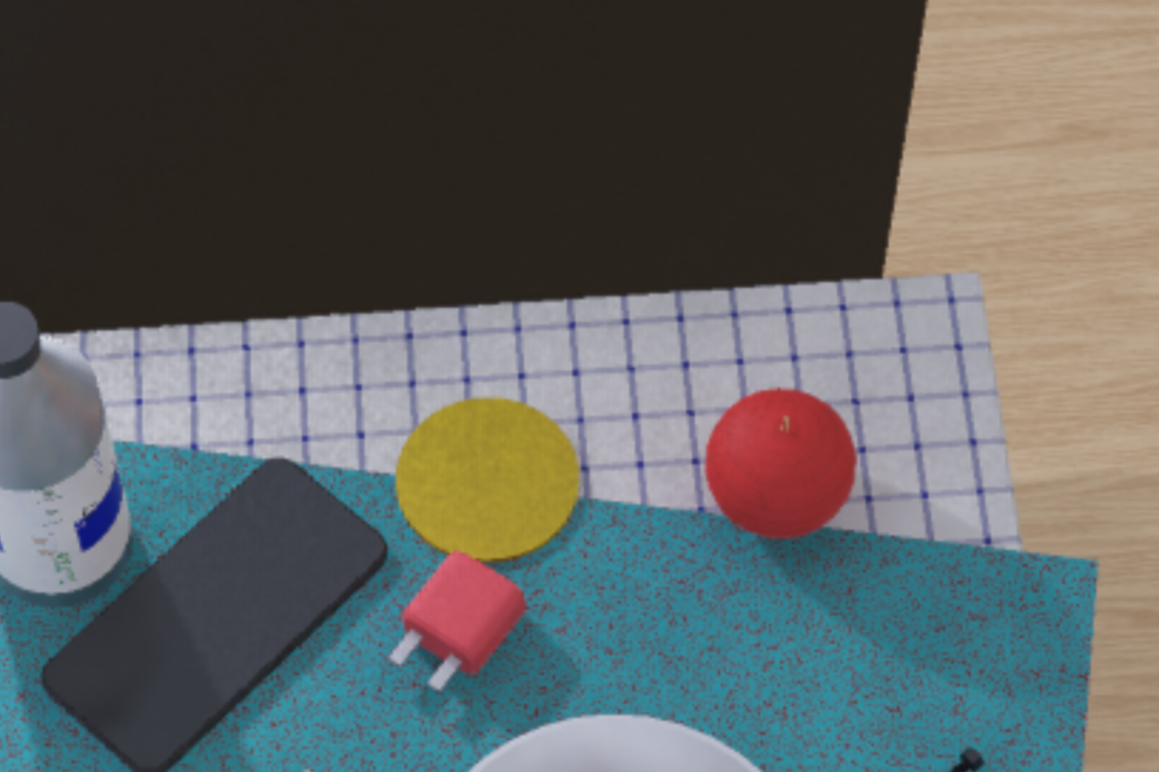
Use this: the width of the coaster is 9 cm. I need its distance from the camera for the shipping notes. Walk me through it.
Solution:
True span = 9.0 cm (your figure)
Edge pixels: (397, 480), (579, 480)
Apparent span = 579 − 397 = 182 px
Focal length ≈ 3420 px
Distance from the camera = focal length × true span ÷ apparent span = 3420 × 9.0 ÷ 182 = 169.1 cm
